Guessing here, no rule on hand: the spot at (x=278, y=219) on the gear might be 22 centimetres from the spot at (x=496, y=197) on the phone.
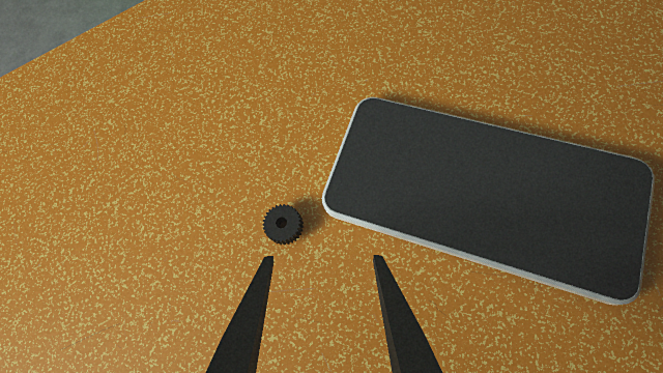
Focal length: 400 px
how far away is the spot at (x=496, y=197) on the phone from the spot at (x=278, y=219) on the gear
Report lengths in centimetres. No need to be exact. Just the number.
12
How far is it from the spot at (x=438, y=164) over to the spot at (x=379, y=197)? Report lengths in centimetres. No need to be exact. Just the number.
4
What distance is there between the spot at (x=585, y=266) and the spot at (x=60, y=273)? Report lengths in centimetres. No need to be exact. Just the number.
29
